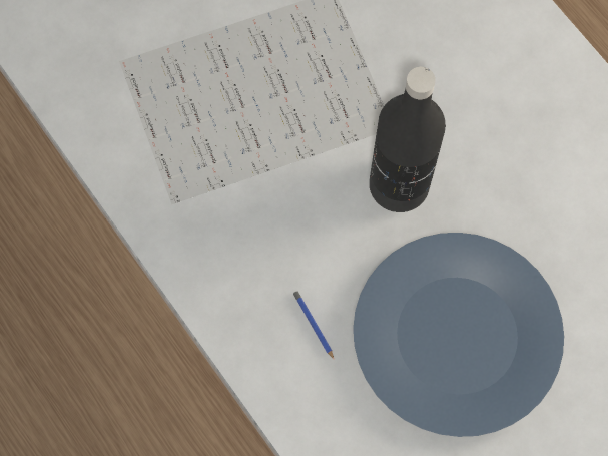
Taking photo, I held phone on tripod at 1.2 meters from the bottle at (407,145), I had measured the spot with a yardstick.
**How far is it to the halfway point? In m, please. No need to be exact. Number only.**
0.6

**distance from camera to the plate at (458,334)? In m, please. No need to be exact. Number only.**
1.3

